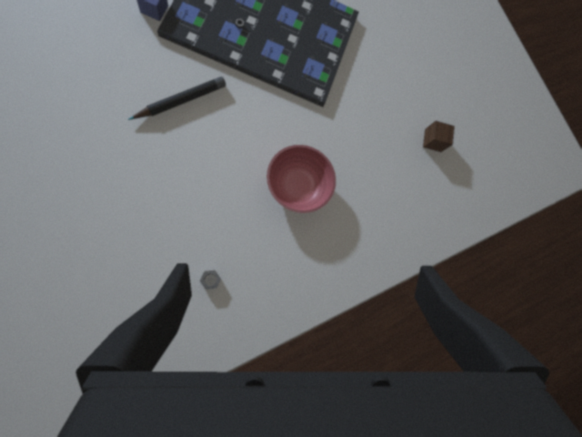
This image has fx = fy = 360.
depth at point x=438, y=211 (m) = 0.45
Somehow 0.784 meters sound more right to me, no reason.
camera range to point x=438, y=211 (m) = 0.45
